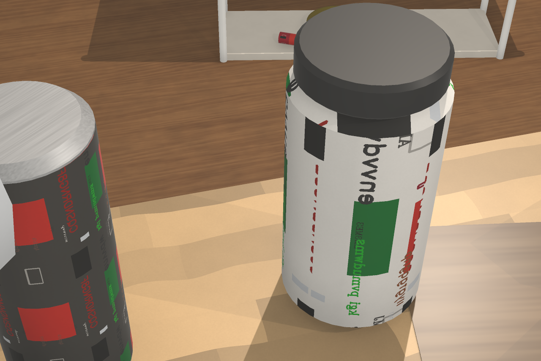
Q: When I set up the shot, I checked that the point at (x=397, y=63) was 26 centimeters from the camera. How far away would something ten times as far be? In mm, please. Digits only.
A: 2600
